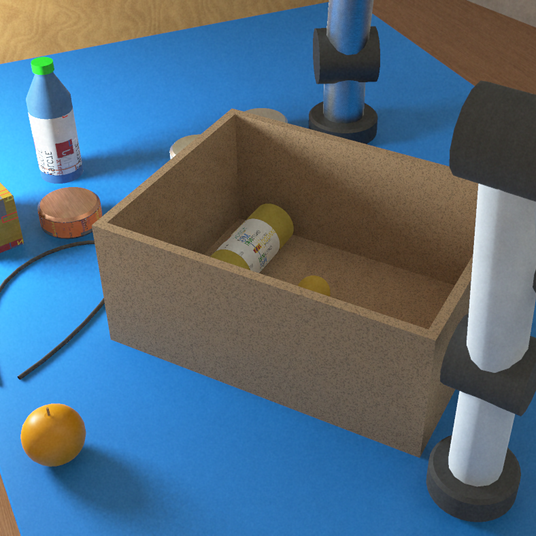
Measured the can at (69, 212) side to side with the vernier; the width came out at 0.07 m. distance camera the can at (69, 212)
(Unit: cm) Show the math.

Real size ≈ 7.0 cm (given)
Edges: (39, 218), (100, 207)
Size in pixels = √((100 − 39)² + (218 − 207)²) = 62 px
Focal length ≈ 910 px
Depth = focal length × real size / size in pixels = 910 × 7.0 / 62 = 102.7 cm
